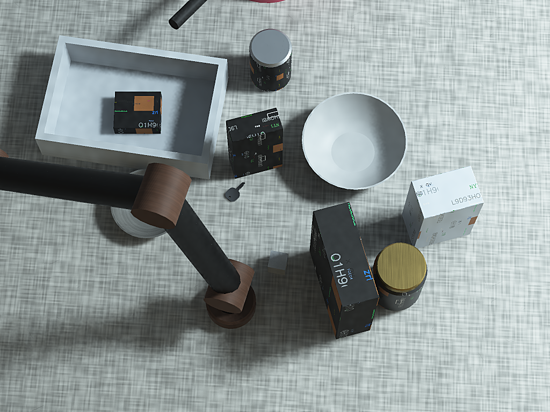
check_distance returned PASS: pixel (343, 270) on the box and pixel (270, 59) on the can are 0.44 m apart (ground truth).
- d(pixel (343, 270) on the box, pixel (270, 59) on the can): 0.44 m
